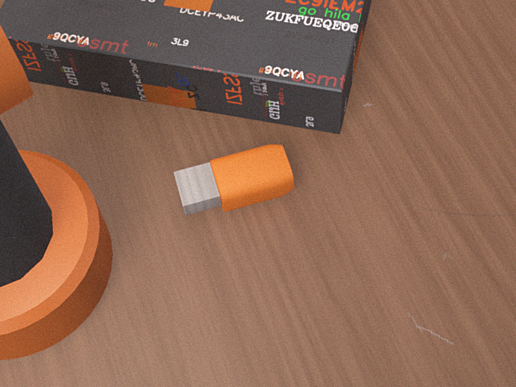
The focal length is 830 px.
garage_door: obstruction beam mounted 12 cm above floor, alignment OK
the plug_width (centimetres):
2.4
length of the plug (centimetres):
5.2
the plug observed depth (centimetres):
37.7
